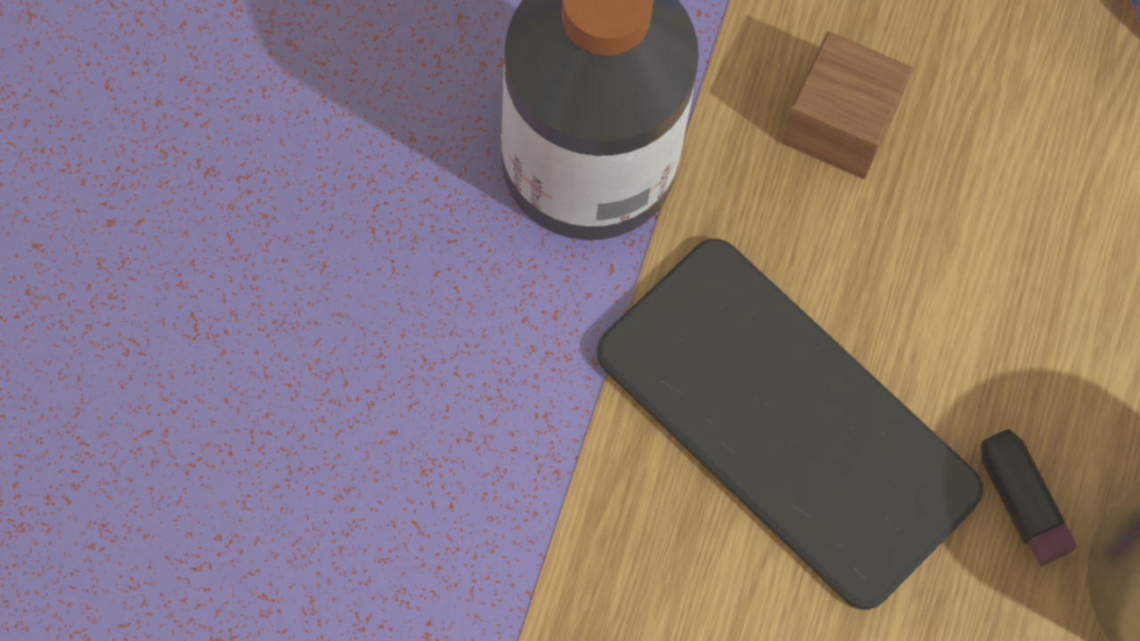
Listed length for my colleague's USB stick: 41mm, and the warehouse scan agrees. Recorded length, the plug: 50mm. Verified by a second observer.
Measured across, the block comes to 35mm.
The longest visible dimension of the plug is 50mm.
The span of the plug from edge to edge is 17mm.
